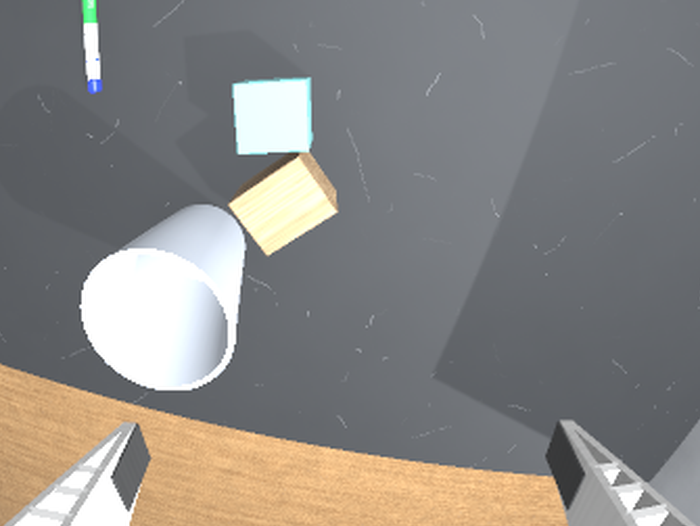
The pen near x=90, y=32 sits 0.245 m from the camera.
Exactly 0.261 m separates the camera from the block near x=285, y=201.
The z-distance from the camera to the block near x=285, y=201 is 0.261 m.
